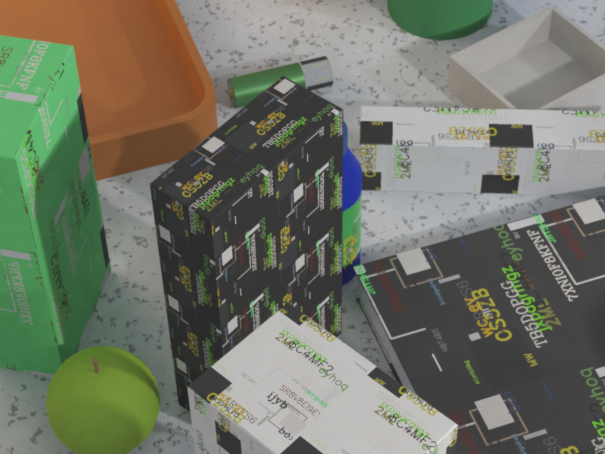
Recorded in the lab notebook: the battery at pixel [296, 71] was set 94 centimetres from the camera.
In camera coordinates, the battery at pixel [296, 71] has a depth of 94 centimetres.
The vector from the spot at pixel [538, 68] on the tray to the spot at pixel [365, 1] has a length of 13.2 centimetres.
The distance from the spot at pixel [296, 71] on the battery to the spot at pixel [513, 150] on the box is 15.8 centimetres.
